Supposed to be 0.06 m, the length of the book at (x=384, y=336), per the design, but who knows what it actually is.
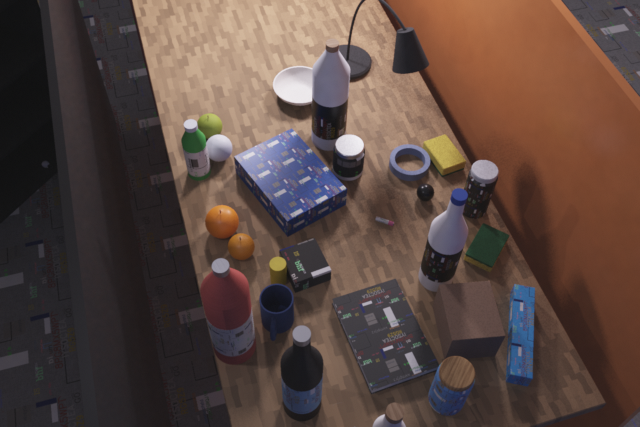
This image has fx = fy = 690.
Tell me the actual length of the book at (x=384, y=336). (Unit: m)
0.22 m
